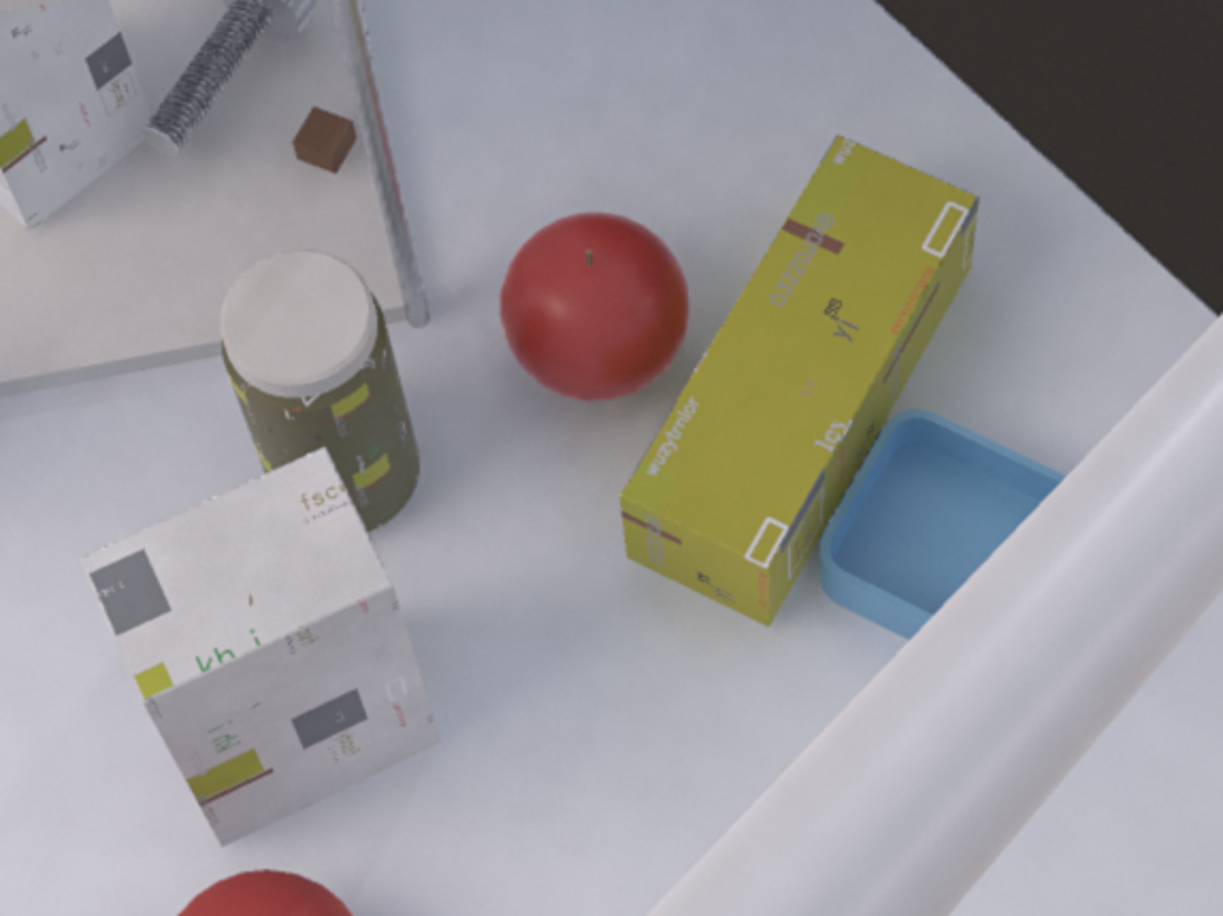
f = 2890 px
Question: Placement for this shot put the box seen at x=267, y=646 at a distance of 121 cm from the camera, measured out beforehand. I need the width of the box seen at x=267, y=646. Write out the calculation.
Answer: Distance from the camera ~ 121.0 cm (your figure)
Edges: (146, 704), (394, 590)
Apparent span = sqrt((394 - 146)**2 + (704 - 590)**2) = 273 px
Real span = distance from the camera * apparent span / focal length = 121.0 * 273 / 2890 = 11.4 cm
